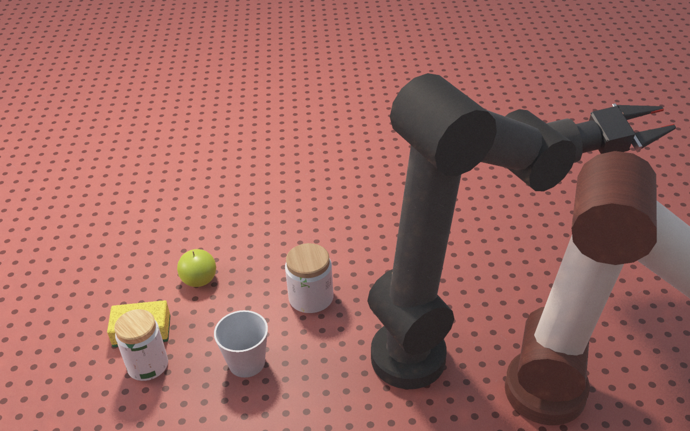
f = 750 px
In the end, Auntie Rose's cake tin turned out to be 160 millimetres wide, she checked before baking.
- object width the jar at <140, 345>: 66 millimetres.
